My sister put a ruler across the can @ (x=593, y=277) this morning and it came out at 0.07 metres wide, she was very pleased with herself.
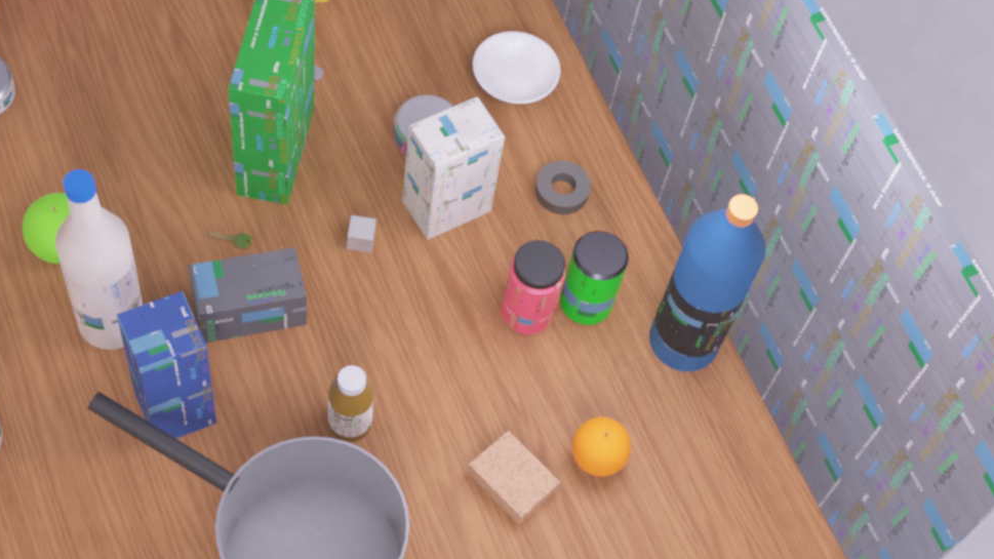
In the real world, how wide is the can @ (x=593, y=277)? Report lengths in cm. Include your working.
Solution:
Physical size ≈ 7.0 cm (as stated)
Answer: 7.0 cm
